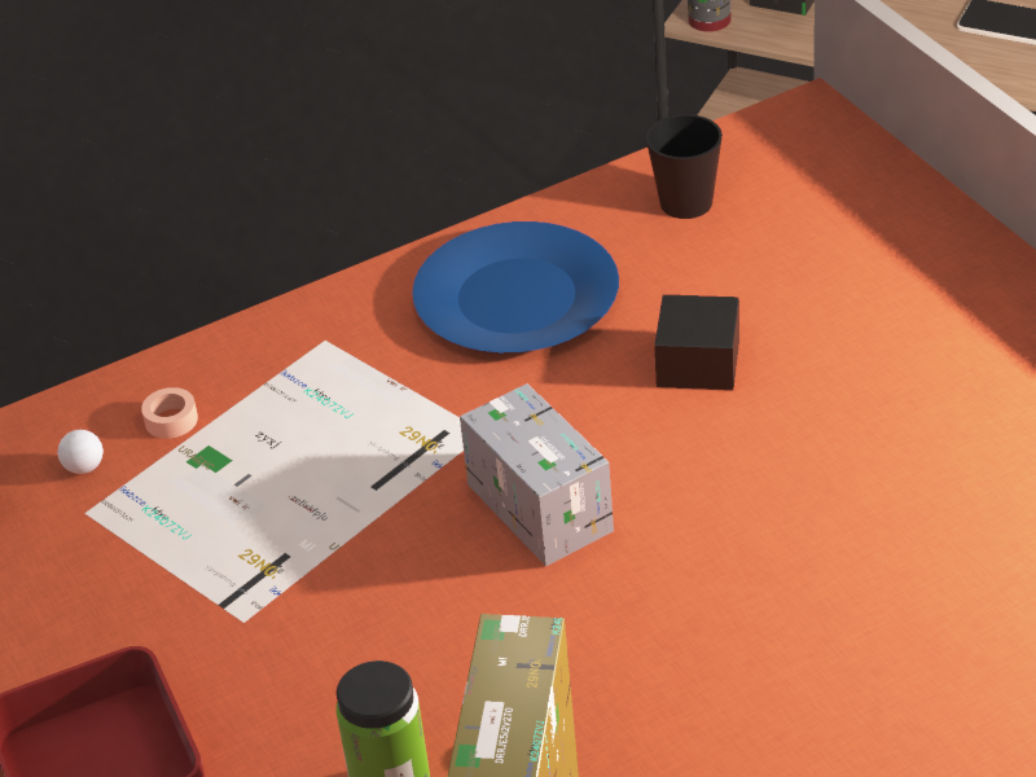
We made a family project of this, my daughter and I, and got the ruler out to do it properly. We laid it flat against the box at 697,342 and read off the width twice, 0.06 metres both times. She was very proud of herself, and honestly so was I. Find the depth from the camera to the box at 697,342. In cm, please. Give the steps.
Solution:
Physical span = 6.0 cm (your figure)
Edge pixels: (656, 340), (738, 343)
Span in pixels = √((738 - 656)² + (343 - 340)²) = 82 px
Focal length ≈ 2380 px
Depth = focal length × physical span / span in pixels = 2380 × 6.0 / 82 = 174.1 cm
